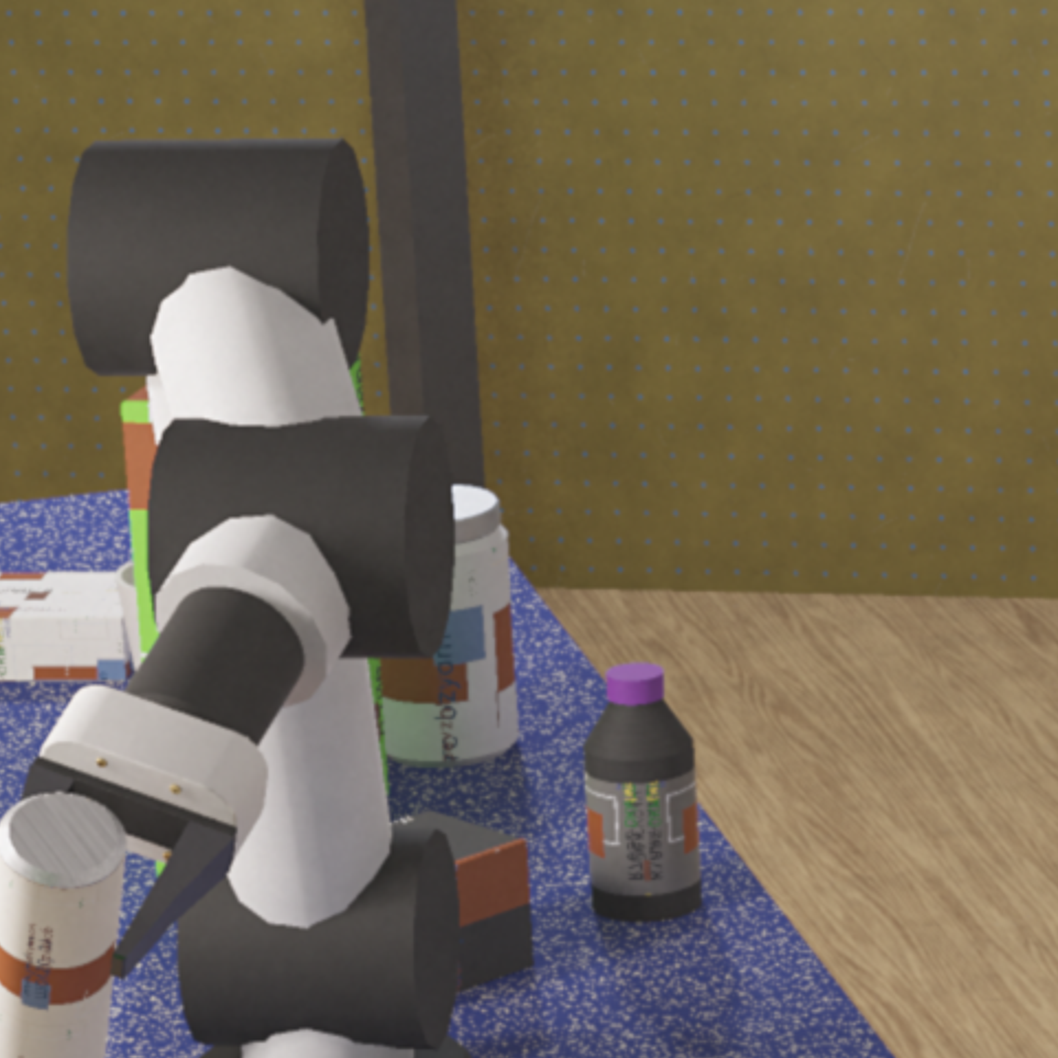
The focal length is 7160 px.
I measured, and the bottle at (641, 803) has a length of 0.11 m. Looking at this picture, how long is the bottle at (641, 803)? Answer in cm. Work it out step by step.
Actual span ~ 11.0 cm (given)
So the length is 11.0 cm.
